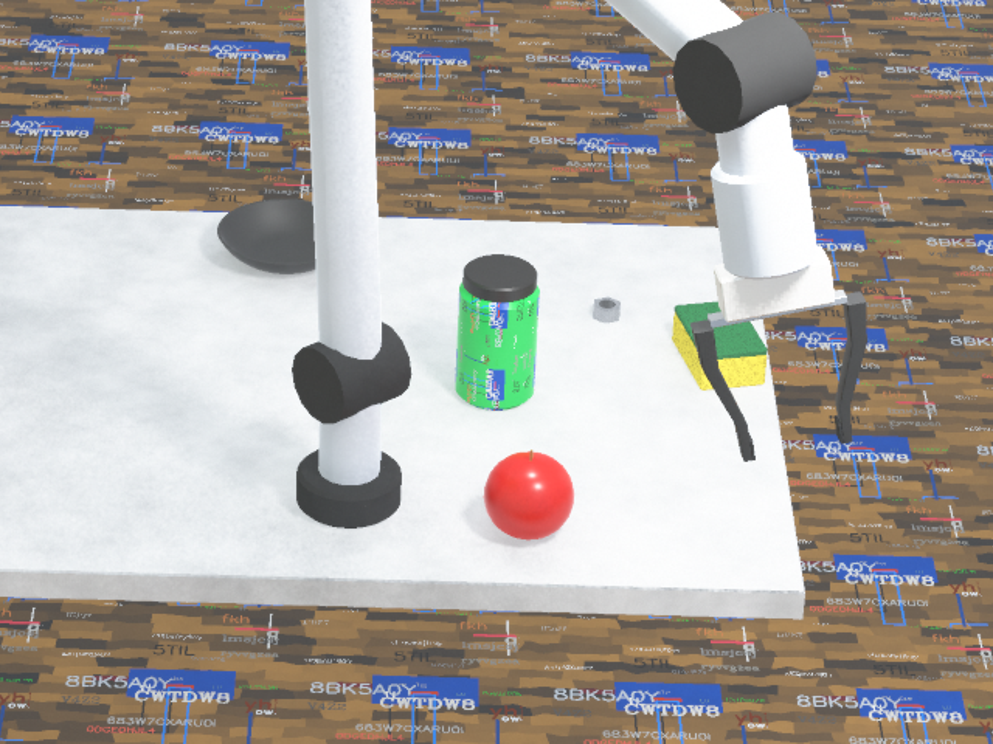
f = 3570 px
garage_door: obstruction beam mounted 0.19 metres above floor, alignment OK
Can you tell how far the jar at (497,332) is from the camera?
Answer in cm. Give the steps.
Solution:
True size ≈ 7.3 cm
Edge pixels: (458, 330), (537, 334)
Apparent size = √((537 − 458)² + (334 − 330)²) = 79 px
Depth = focal length × true size ÷ apparent size = 3570 × 7.3 ÷ 79 = 329.9 cm
